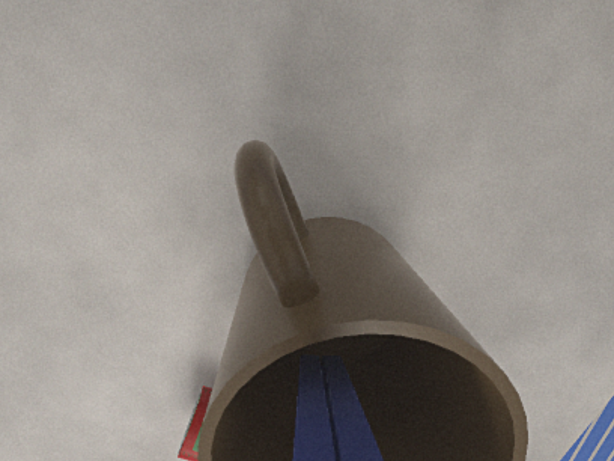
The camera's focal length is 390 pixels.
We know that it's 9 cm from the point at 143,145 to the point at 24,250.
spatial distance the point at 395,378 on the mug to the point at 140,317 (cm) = 15
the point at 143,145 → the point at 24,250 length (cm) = 9
